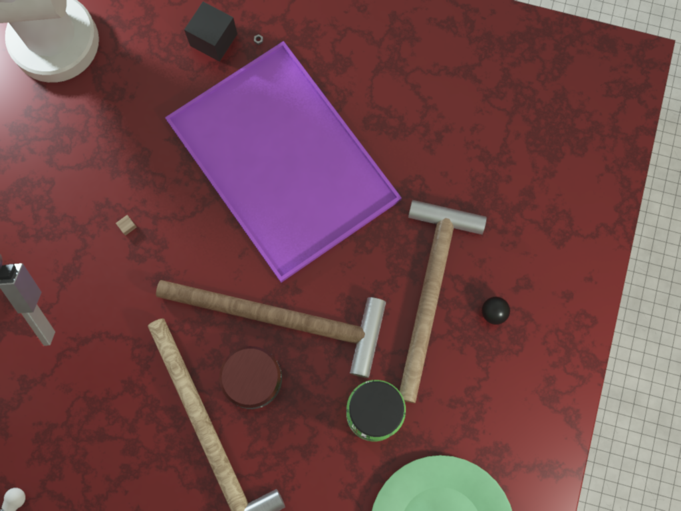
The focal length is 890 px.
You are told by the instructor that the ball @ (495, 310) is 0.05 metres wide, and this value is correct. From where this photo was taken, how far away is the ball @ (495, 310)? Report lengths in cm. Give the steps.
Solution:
Physical span = 5.0 cm (your figure)
Edge pixels: (481, 310), (509, 310)
Span in pixels = 509 - 481 = 28 px
Depth = focal length * physical span / span in pixels = 890 * 5.0 / 28 = 158.9 cm
